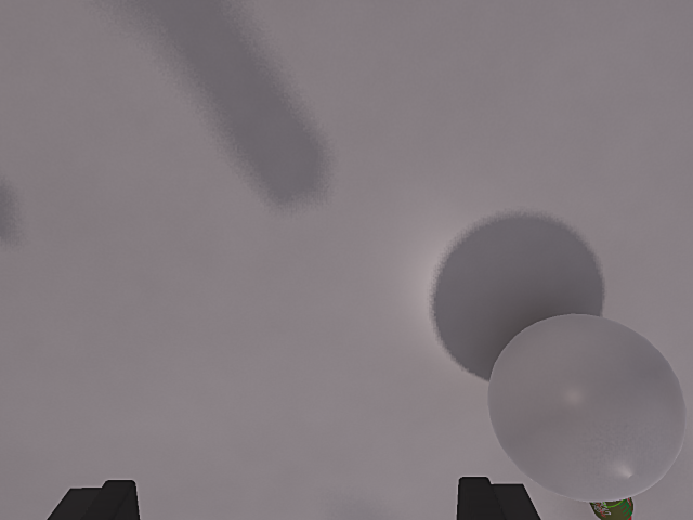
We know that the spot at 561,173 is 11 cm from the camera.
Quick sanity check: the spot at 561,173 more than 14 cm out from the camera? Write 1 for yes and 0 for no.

0

